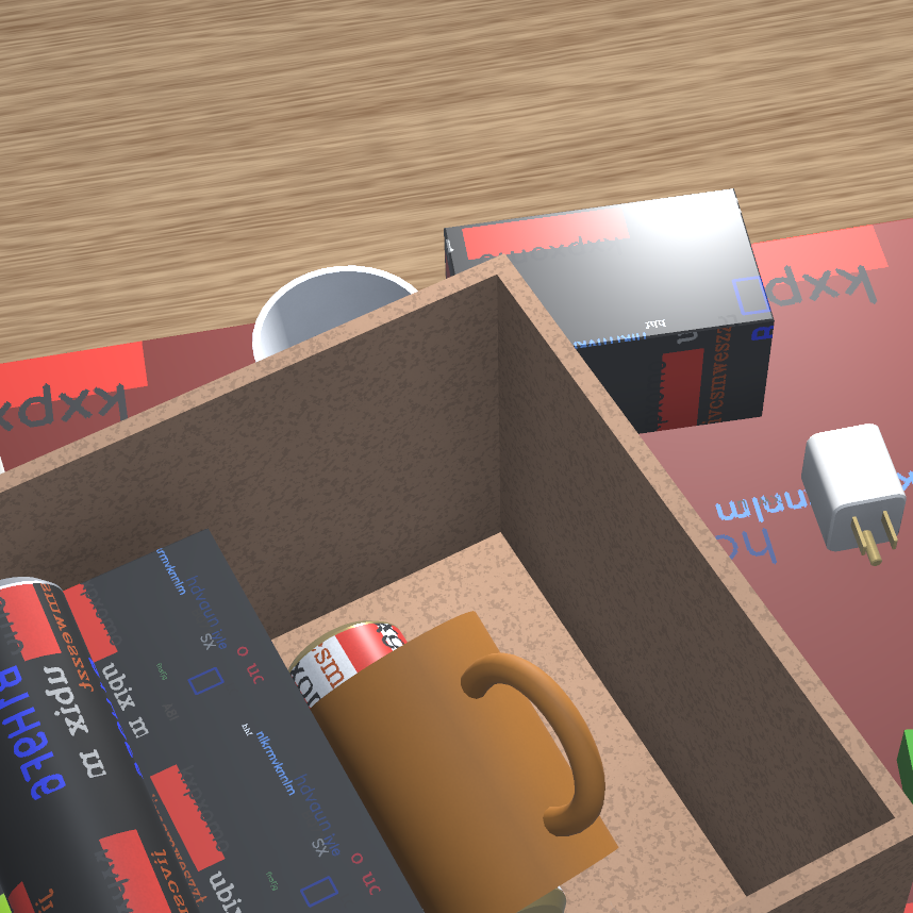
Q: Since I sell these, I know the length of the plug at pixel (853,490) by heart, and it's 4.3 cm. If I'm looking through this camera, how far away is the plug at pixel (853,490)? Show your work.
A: Physical size = 4.3 cm (your figure)
Edges: (832, 430), (880, 561)
Size in the image = √((880 - 832)² + (561 - 430)²) = 140 px
Focal length ≈ 2420 px
Distance = focal length · physical size / size in the image = 2420 · 4.3 / 140 = 74.3 cm
